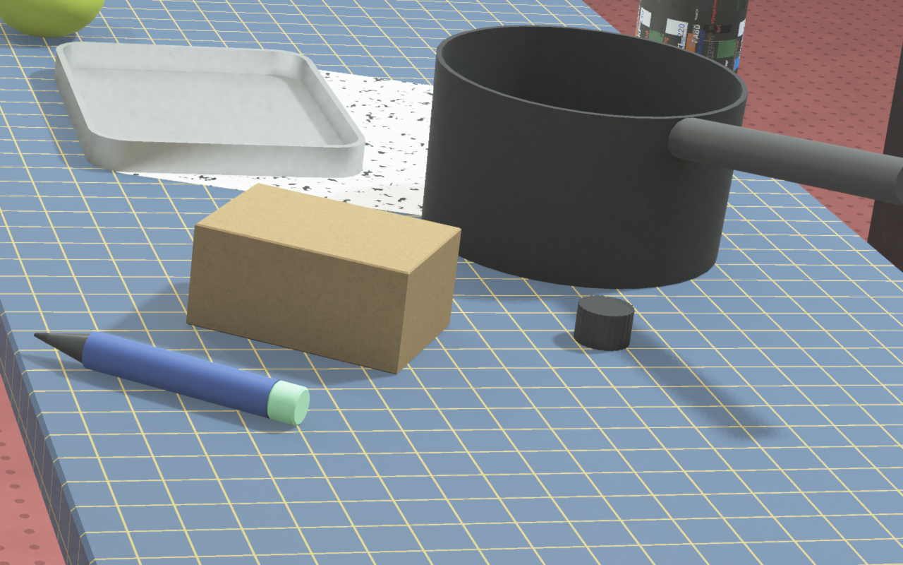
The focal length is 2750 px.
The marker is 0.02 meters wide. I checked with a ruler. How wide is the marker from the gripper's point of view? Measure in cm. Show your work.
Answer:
True size ~ 2.0 cm (your figure)
No estimate is needed, so the answer is 2.0 cm.
